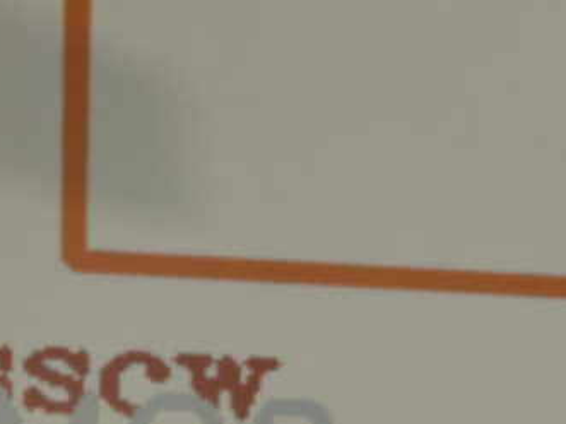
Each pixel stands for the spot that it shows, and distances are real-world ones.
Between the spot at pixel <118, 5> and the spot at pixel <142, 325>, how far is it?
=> My estimate is 0.031 meters.
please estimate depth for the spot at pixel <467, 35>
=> Close to 0.109 meters.
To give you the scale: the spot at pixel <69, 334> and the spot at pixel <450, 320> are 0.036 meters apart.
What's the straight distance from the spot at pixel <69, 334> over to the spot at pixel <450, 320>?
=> Straight line: 0.036 meters.
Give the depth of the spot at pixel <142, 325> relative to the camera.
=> The depth is 0.119 meters.
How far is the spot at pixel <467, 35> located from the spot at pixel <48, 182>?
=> Straight line: 0.04 meters.
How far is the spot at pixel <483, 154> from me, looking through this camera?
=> That's 0.113 meters.
